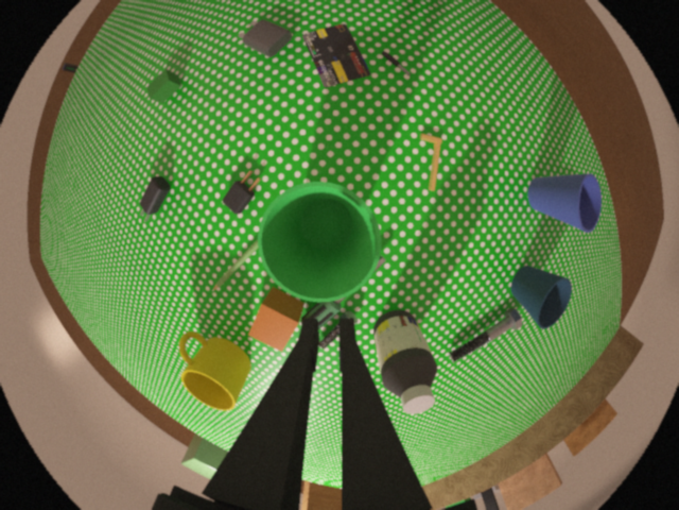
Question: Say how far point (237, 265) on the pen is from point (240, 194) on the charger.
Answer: The straight-line distance between point (237, 265) on the pen and point (240, 194) on the charger is 8.5 cm.

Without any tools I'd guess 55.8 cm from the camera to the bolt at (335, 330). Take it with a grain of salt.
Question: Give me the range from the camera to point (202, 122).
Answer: The depth at point (202, 122) is 20.5 cm.

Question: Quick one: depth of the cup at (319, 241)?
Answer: The distance between the lens and the cup at (319, 241) is 24.4 cm.

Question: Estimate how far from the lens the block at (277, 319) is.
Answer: The block at (277, 319) is at a depth of 23 cm.

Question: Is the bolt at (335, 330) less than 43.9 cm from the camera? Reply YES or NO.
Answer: YES.

